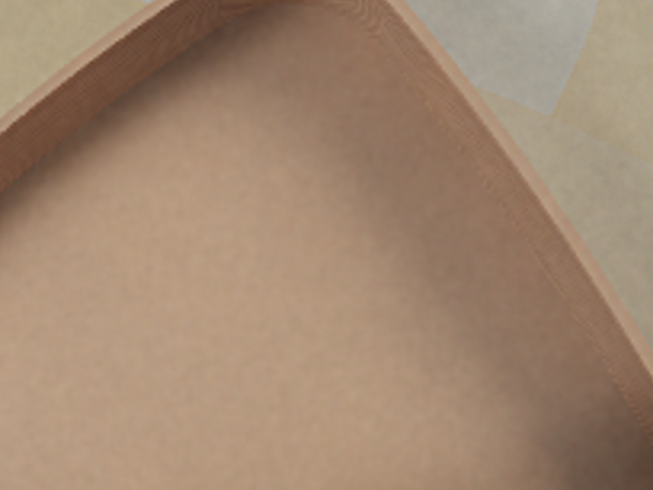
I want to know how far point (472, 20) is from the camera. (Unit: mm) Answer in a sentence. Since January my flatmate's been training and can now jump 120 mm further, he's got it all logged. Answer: Point (472, 20) sits 164 mm from the camera.
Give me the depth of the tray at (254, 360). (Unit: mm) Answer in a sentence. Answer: The tray at (254, 360) is at a depth of 152 mm.
